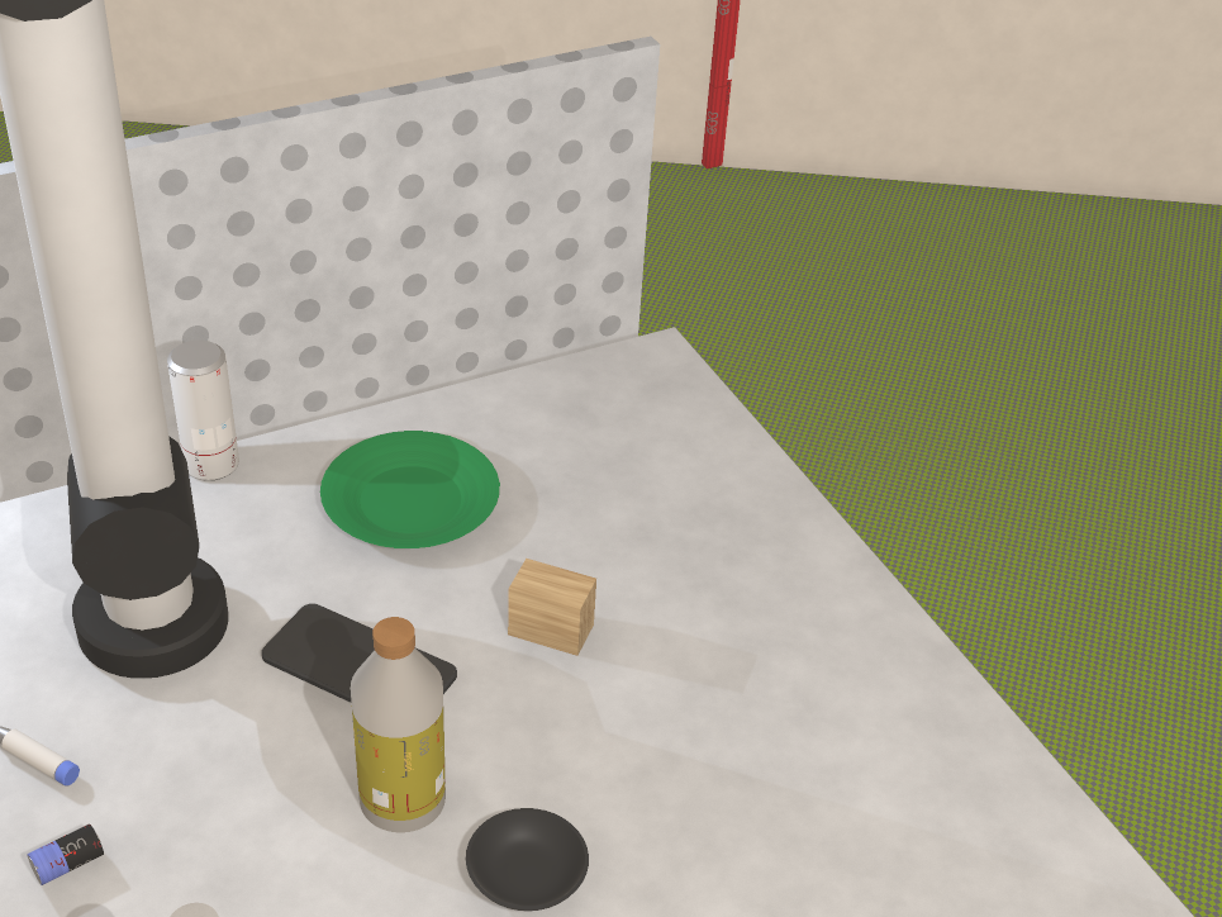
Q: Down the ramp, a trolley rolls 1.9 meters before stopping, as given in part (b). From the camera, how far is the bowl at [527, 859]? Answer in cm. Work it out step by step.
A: Real size: about 9.2 cm
Endpoints: (466, 859), (588, 859)
Apparent size = 588 - 466 = 122 px
Focal length: about 1650 px
Distance = focal length * real size / apparent size = 1650 * 9.2 / 122 = 124.4 cm
